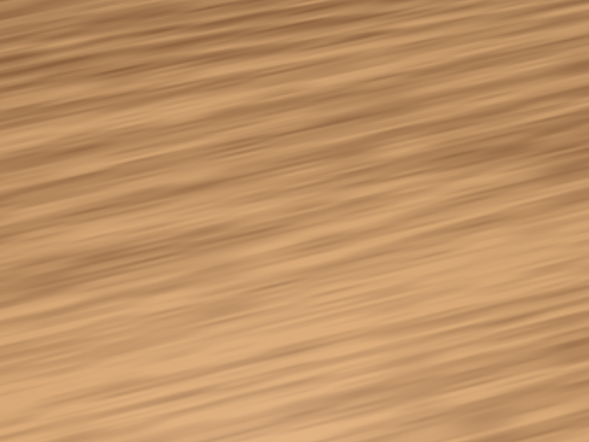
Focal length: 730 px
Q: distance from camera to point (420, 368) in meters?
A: Around 0.246 m
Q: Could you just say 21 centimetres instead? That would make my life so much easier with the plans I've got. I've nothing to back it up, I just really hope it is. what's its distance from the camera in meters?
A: Around 0.246 m
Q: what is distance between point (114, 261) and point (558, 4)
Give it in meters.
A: Around 0.195 m
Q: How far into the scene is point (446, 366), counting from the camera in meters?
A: Around 0.246 m
